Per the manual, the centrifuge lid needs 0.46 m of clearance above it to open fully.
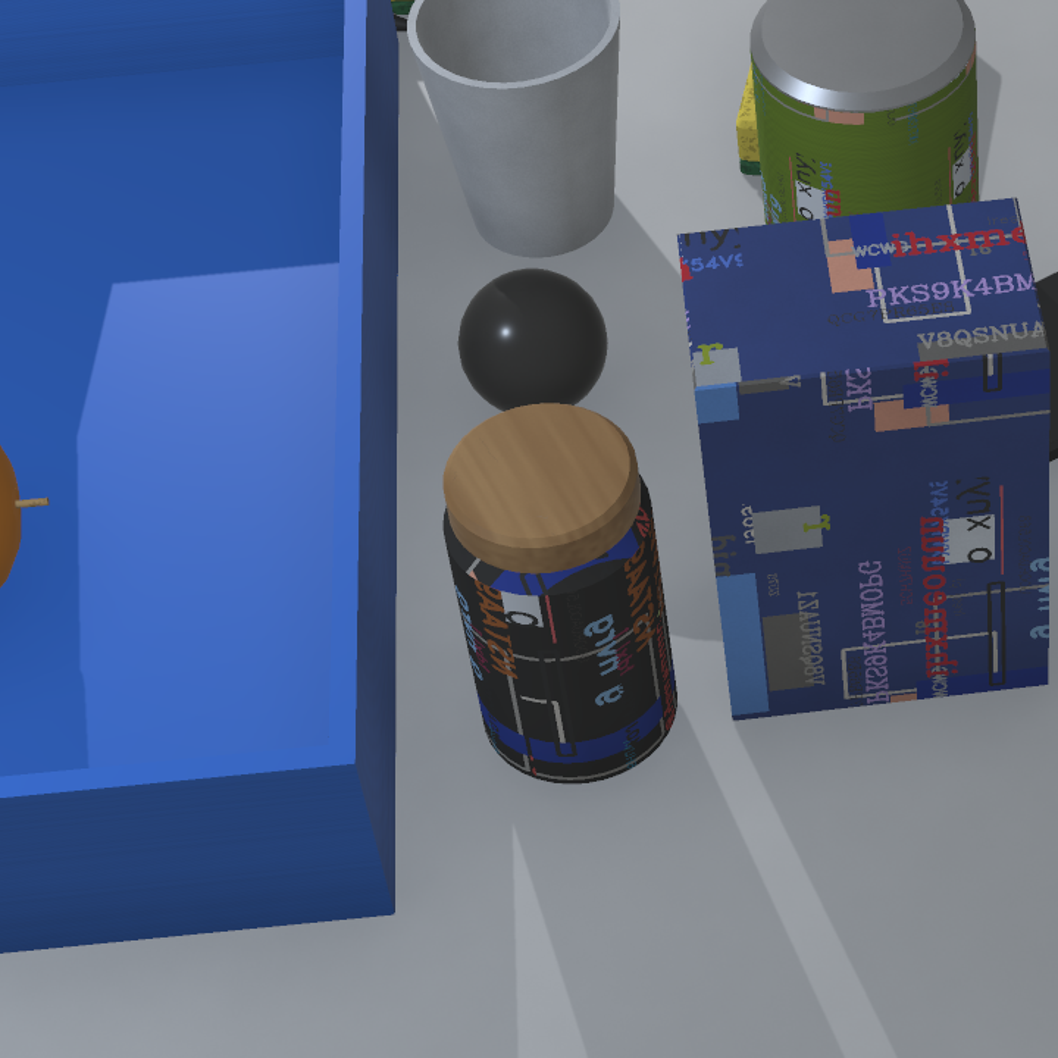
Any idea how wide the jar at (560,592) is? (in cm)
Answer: 5.9
